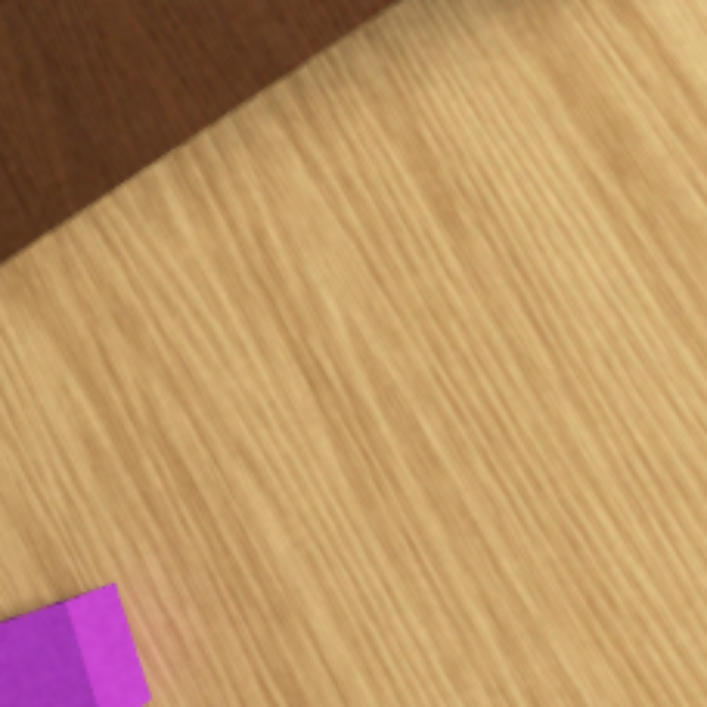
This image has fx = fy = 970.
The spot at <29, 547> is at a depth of 9.9 in.
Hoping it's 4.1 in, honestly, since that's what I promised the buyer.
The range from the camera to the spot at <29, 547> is 9.9 in.
